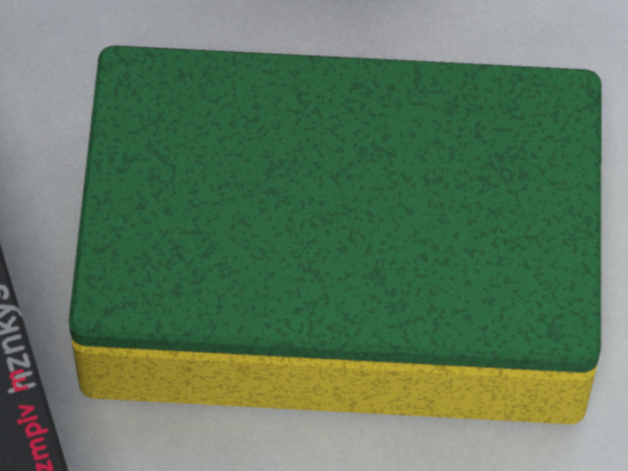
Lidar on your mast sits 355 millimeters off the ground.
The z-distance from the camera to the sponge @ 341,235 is 465 millimeters.
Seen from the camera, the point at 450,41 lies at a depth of 519 millimeters.
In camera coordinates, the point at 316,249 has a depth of 463 millimeters.
